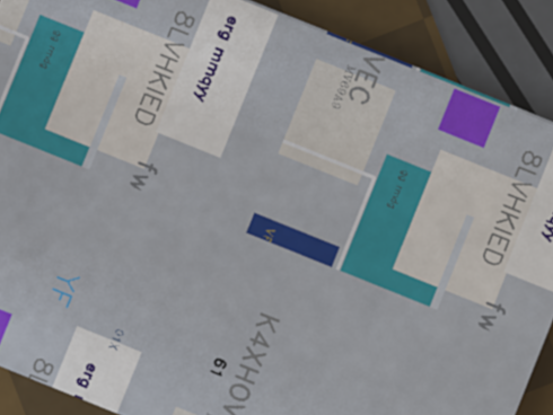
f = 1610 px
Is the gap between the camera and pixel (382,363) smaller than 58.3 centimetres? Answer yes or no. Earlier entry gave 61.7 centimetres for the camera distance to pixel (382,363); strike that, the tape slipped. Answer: yes
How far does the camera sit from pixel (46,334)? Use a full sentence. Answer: The distance between the lens and pixel (46,334) is 46.9 centimetres.
